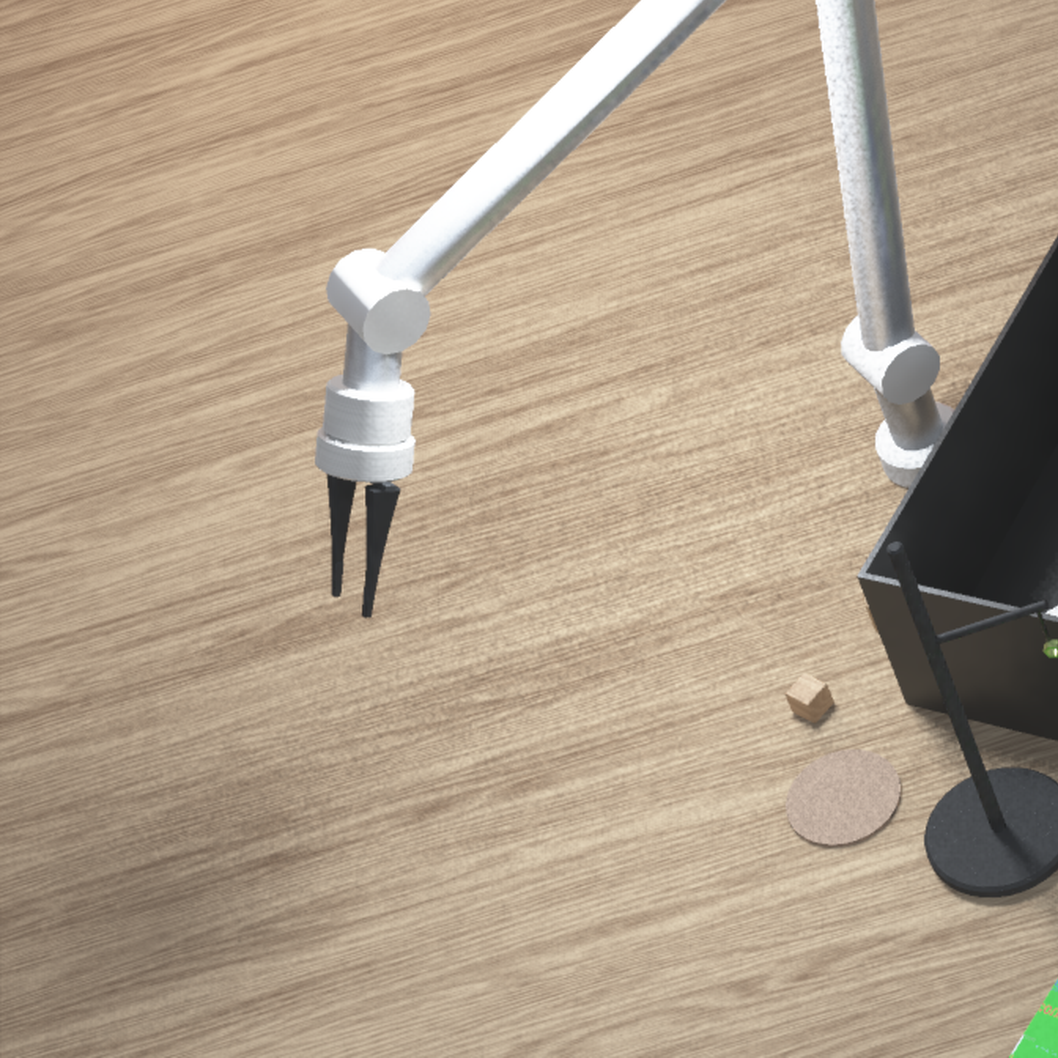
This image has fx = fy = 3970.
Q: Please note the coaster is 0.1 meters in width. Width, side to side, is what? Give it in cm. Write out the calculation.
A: Actual size ≈ 10.0 cm (from the question)
No estimate is needed, so the answer is 10.0 cm.
